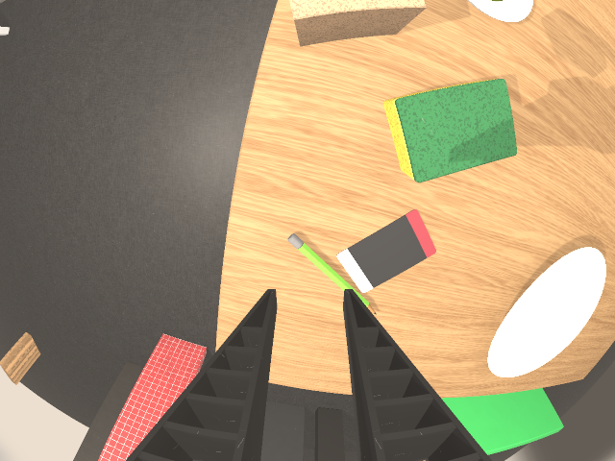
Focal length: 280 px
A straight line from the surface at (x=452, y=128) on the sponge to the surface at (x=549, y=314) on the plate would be 0.344 metres long.
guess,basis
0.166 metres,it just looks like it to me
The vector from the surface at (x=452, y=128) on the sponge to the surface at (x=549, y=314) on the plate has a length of 0.344 metres.
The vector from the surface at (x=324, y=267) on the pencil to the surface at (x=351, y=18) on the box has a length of 0.202 metres.
